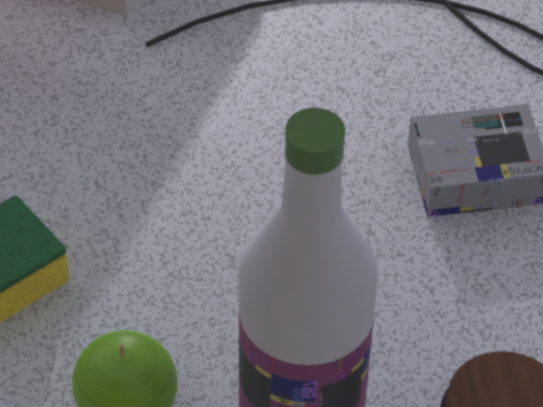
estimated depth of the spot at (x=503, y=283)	122.3 cm
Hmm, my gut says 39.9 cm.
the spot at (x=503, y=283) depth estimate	122.3 cm
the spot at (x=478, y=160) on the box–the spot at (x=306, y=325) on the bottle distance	32 cm
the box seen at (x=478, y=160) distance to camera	125 cm
